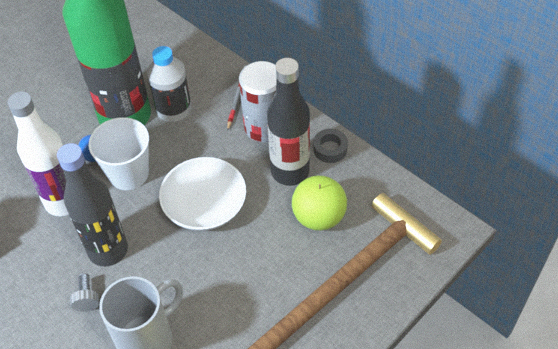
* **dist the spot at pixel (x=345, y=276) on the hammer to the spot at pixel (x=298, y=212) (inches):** 4.4
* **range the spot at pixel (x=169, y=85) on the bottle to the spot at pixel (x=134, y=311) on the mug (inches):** 14
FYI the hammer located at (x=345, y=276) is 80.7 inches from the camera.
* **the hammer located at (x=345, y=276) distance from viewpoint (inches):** 80.7
